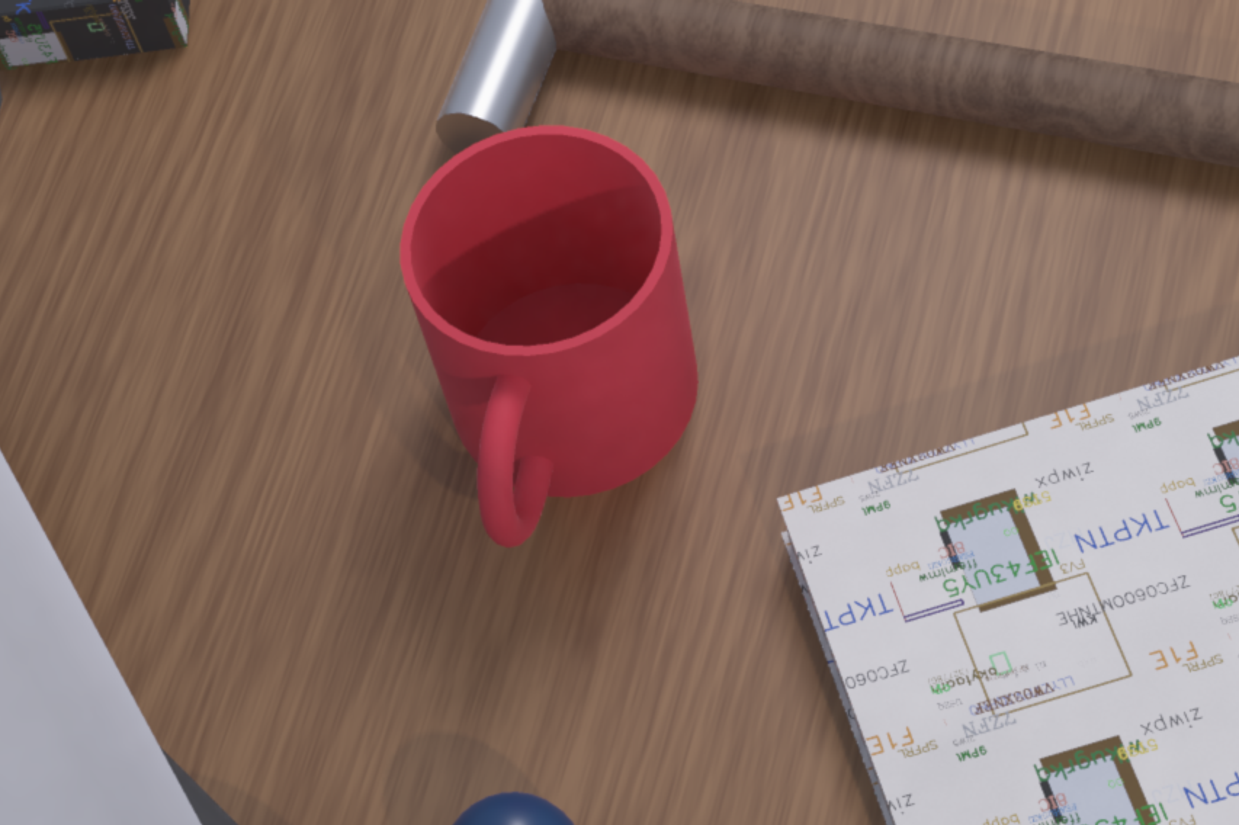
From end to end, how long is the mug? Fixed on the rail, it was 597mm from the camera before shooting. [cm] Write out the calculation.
Distance from the camera: about 59.7 cm (from the question)
Edges: (502, 134), (615, 487)
Size in pixels = sqrt((615 - 502)^2 + (487 - 134)^2) = 371 px
Focal length: about 2450 px
Actual size = distance from the camera * size in pixels / focal length = 59.7 * 371 / 2450 = 9.0 cm
